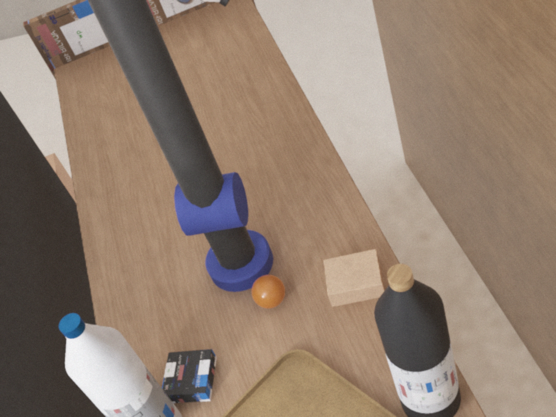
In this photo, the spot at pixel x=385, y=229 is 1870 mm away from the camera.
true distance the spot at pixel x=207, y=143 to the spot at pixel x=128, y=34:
177 mm
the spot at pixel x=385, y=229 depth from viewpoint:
1870 mm
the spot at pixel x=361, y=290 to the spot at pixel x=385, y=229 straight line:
924 mm
